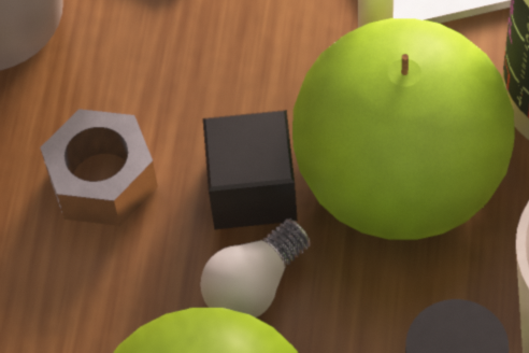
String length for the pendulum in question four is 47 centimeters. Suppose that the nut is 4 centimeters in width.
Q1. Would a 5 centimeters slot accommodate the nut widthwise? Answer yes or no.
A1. yes

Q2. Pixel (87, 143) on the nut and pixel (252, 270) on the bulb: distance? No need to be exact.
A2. 10 centimeters

